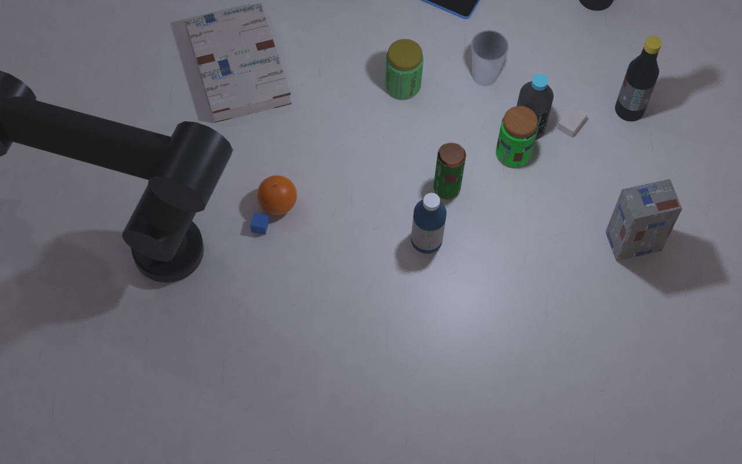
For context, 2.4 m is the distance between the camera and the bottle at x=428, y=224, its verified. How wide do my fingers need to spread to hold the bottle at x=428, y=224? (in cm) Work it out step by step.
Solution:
Depth = 240.0 cm, as given
Opposite edges: (413, 221), (444, 225)
Apparent span = √((444 - 413)² + (225 - 221)²) = 31 px
Focal length ≈ 1330 px
Real span = depth · apparent span / focal length = 240.0 · 31 / 1330 = 5.6 cm
